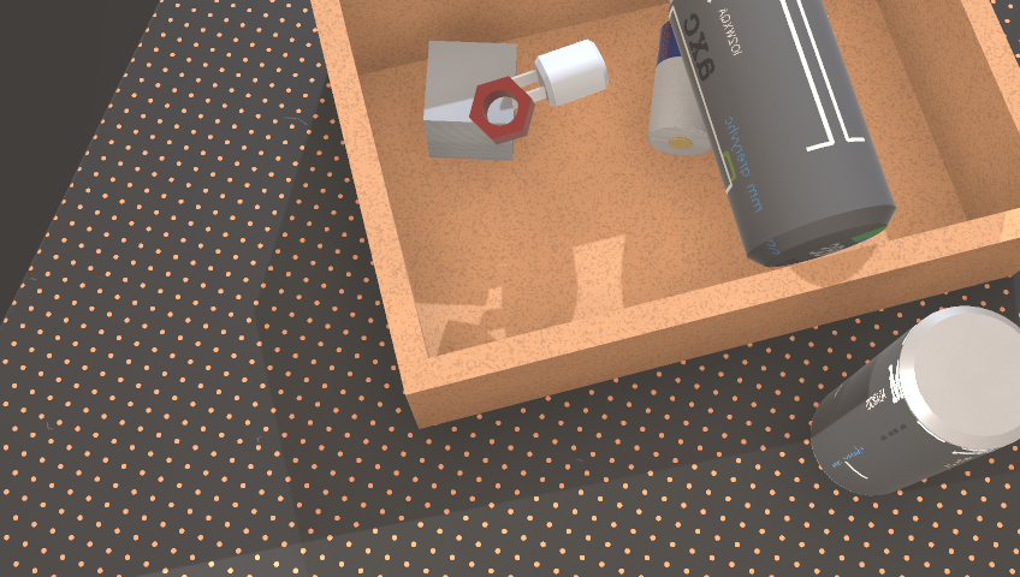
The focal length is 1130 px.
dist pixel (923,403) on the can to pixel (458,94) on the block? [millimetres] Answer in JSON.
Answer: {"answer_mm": 255}
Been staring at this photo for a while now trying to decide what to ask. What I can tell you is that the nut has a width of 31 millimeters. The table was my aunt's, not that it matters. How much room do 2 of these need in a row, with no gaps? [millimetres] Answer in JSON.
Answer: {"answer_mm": 62}
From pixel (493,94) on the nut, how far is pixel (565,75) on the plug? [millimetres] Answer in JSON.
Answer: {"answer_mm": 34}
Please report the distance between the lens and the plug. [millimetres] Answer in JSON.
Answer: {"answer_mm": 512}
